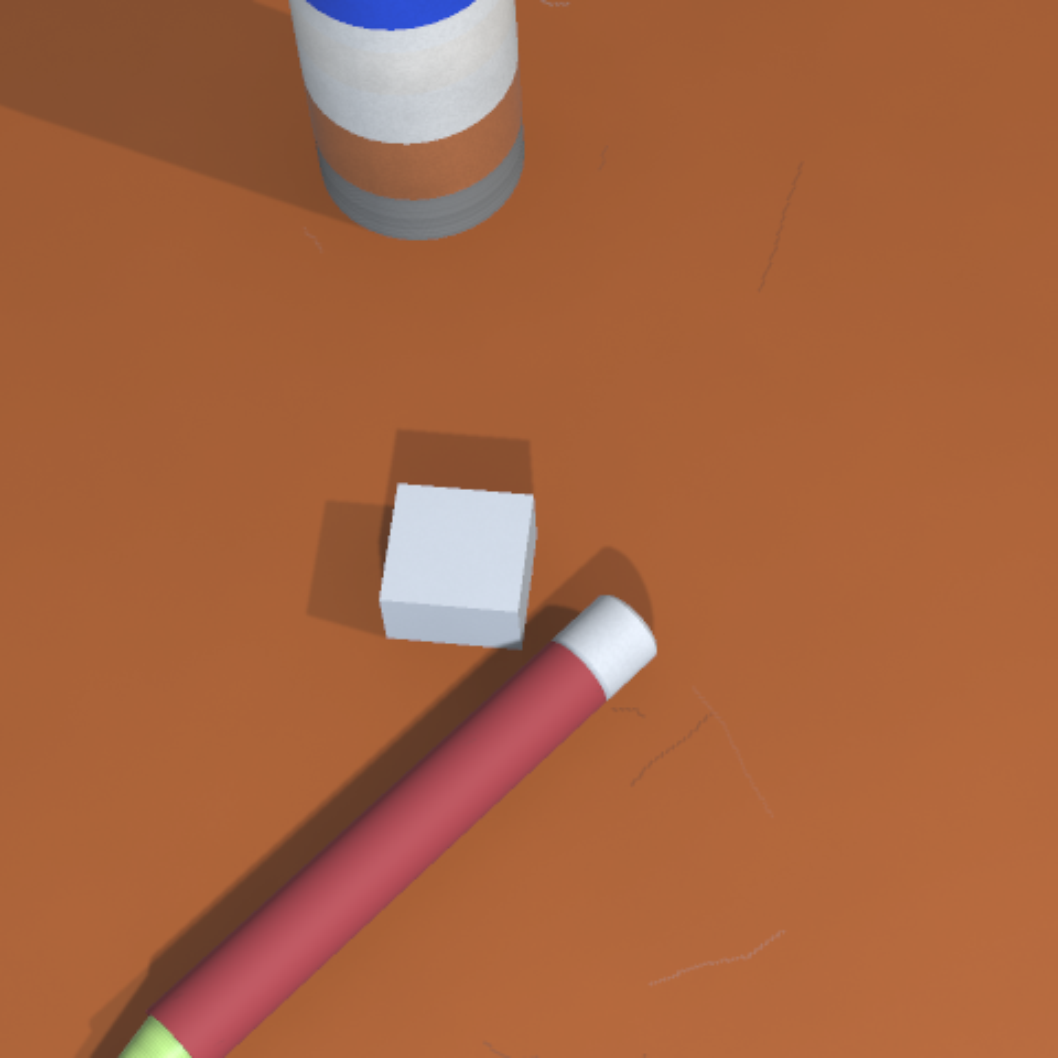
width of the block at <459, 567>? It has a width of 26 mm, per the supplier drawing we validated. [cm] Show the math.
Actual size = 2.6 cm (from the question)
No estimate is needed, so the answer is 2.6 cm.
